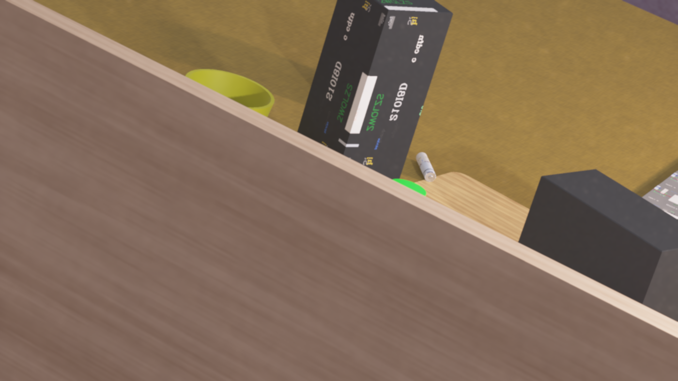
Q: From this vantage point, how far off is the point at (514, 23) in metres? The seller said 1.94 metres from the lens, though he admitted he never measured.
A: 2.58 metres
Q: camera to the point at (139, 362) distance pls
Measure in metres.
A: 1.43 metres
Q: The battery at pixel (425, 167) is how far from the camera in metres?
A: 2.06 metres
